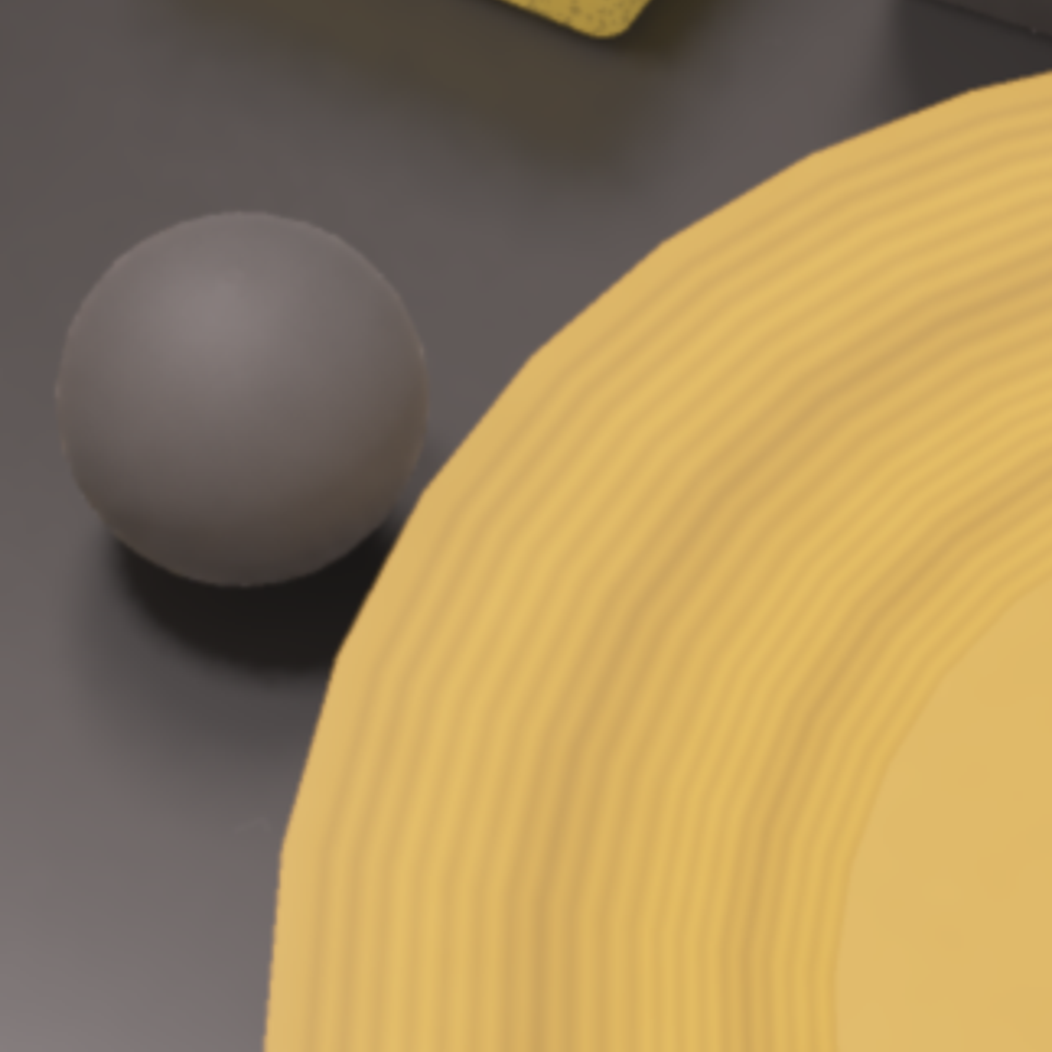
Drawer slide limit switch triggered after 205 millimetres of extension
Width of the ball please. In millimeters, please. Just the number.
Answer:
38
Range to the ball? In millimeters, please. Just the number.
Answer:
302
